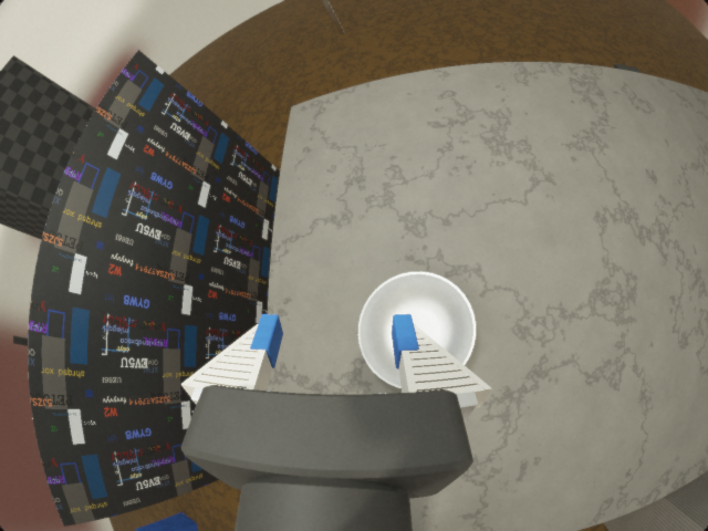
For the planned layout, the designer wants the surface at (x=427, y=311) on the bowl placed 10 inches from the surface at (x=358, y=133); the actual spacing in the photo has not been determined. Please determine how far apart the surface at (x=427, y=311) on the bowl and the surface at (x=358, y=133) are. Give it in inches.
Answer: 15.5 inches
